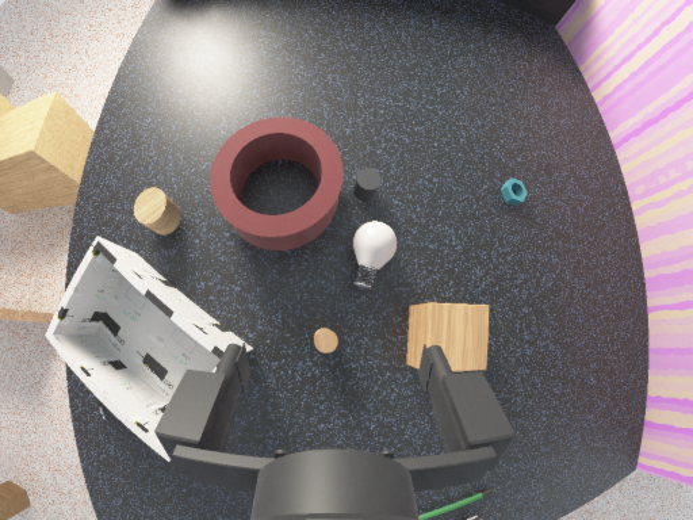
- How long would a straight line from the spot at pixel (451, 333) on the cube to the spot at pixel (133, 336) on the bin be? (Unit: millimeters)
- 284 mm
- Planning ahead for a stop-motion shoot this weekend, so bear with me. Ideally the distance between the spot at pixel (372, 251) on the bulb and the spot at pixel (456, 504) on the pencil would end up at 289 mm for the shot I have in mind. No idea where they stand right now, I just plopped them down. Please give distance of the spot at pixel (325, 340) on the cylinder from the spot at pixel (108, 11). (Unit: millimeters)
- 2608 mm
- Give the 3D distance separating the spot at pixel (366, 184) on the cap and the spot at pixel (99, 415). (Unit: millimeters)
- 357 mm
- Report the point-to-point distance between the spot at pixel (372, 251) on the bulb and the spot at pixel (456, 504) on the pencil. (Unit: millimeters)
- 278 mm
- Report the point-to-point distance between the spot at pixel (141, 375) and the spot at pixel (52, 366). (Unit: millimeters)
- 1263 mm
